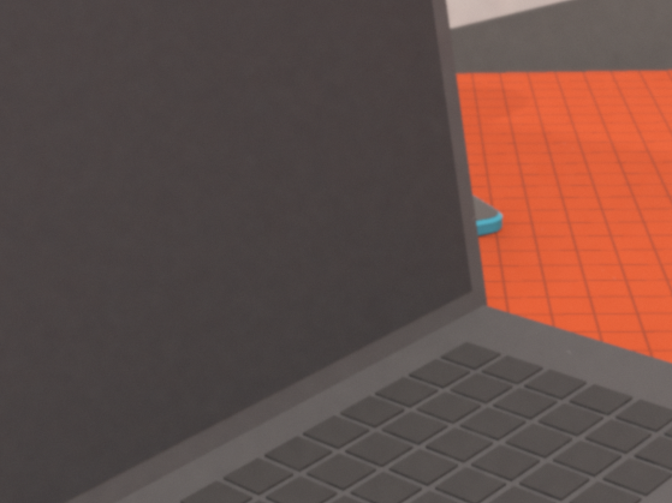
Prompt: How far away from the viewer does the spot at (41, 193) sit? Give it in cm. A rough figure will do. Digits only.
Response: 46

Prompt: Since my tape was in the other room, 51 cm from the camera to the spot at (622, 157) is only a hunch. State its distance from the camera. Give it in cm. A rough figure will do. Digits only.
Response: 82

